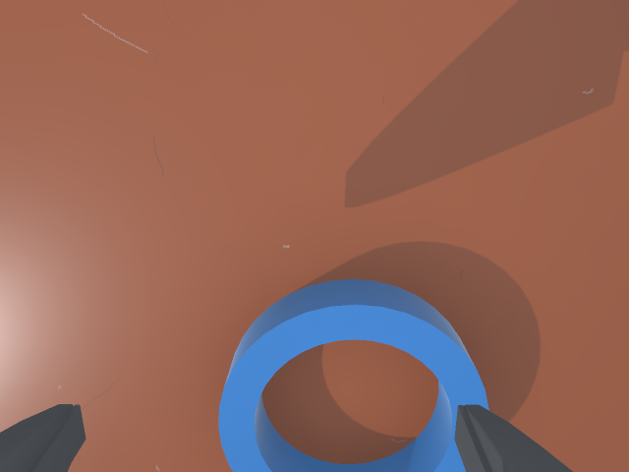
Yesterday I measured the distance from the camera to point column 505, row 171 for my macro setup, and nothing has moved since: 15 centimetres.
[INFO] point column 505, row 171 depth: 15 centimetres
